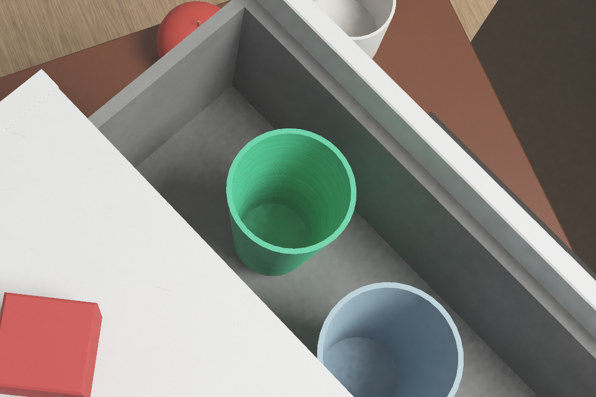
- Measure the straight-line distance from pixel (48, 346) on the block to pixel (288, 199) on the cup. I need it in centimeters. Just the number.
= 25.7
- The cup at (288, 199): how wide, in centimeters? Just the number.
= 8.1
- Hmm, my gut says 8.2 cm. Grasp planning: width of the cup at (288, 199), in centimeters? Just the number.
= 8.1
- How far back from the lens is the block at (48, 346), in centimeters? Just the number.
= 46.4
